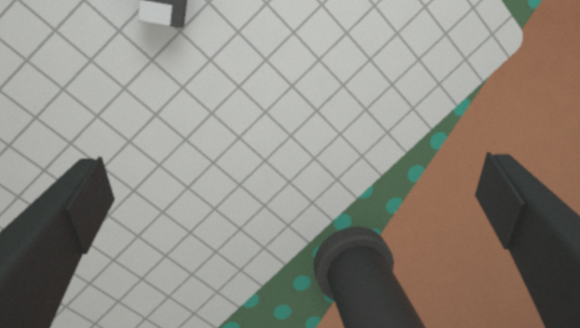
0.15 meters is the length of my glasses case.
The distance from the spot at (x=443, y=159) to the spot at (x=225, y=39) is 1.328 meters.
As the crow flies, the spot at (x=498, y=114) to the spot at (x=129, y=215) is 1.432 meters.
